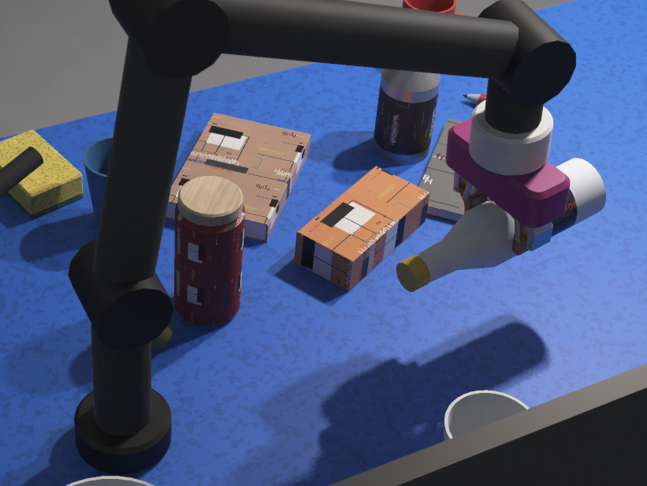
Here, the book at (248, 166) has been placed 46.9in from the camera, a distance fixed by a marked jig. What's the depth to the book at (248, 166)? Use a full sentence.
The z-distance from the camera to the book at (248, 166) is 46.9in.
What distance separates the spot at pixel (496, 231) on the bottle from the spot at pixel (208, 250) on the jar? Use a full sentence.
Measured in 3D, the distance from the spot at pixel (496, 231) on the bottle to the spot at pixel (208, 250) on the jar is 8.2in.
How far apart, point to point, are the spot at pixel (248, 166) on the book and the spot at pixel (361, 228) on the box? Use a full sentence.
From the spot at pixel (248, 166) on the book to the spot at pixel (361, 228) on the box it is 5.1in.
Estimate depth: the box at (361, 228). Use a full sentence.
The z-distance from the camera to the box at (361, 228) is 44.1in.
